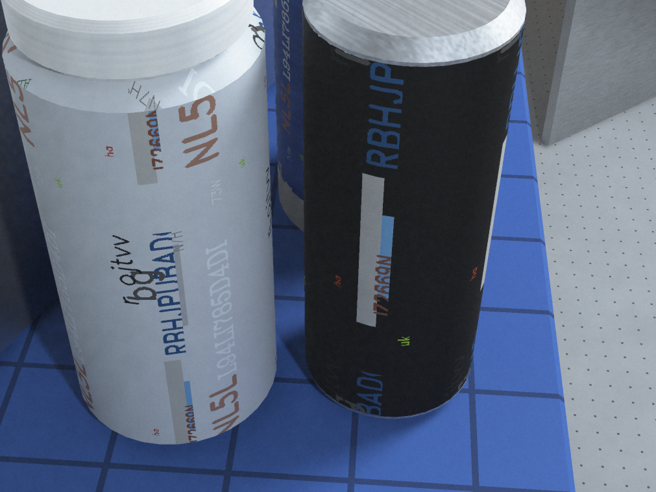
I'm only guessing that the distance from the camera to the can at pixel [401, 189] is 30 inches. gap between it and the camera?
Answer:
About 10.1 inches.
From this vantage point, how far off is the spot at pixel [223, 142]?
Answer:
9.6 inches or so.
